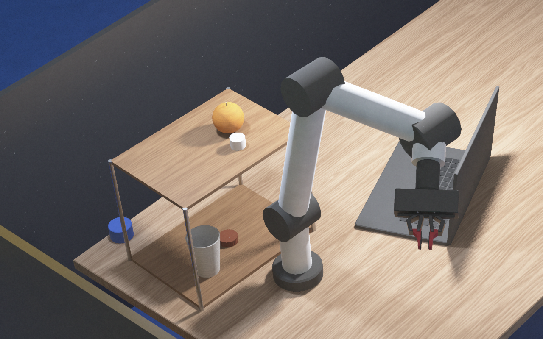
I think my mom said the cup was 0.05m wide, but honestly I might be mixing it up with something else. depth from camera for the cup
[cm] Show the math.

True size ≈ 5.9 cm
Endpoints: (194, 253), (220, 249)
Apparent size = √((220 - 194)² + (253 - 249)²) = 26 px
Focal length ≈ 1450 px
Depth = focal length · true size / apparent size = 1450 · 5.9 / 26 = 329.0 cm
